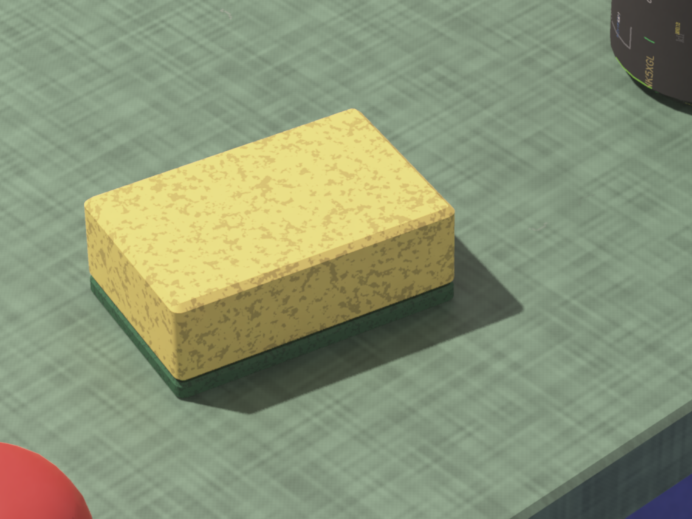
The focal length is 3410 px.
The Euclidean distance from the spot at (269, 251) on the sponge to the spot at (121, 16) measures 19 cm.
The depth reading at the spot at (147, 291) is 99 cm.
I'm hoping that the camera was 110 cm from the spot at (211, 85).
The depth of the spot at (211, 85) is 112 cm.
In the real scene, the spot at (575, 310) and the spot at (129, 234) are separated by 14 cm, point to point.
